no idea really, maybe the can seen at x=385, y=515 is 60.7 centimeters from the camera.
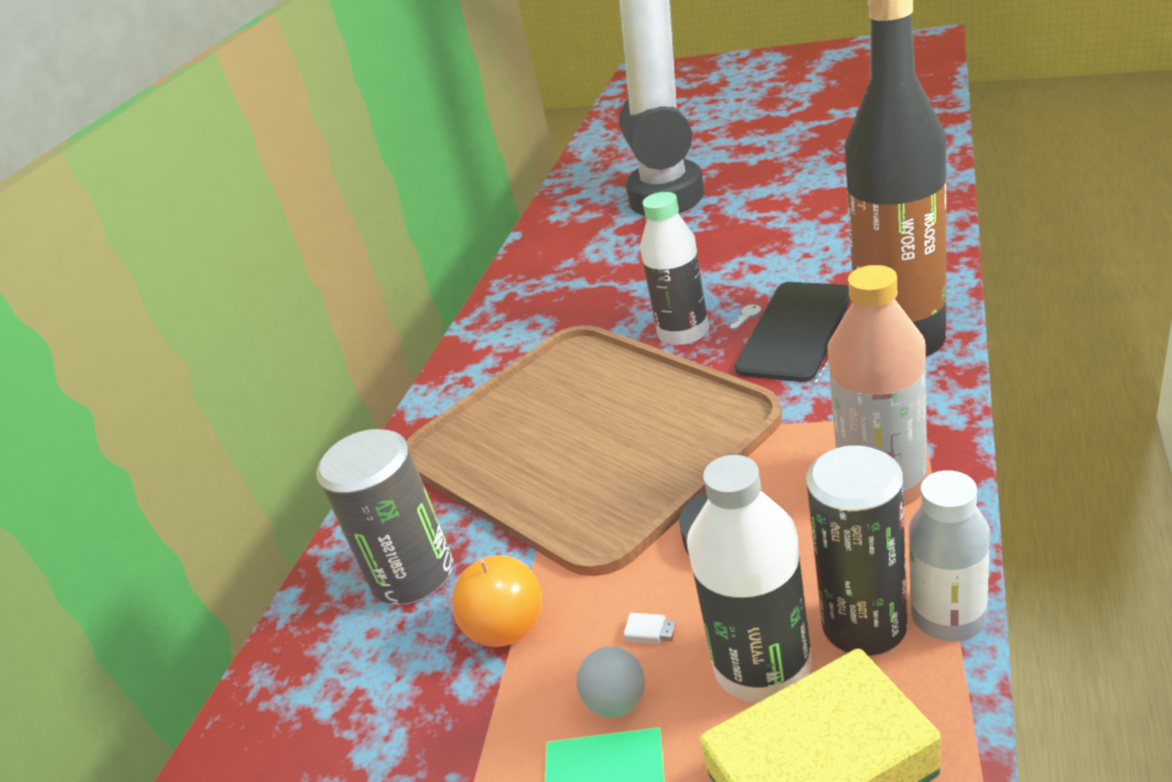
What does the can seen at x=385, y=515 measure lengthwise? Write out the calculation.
Depth: about 72.5 cm
Endpoints: (350, 436), (426, 596)
Size in pixels = sqrt((426 - 350)^2 + (596 - 436)^2) = 177 px
Focal length: about 1000 px
Physical size = depth * size in pixels / focal length = 72.5 * 177 / 1000 = 12.8 cm
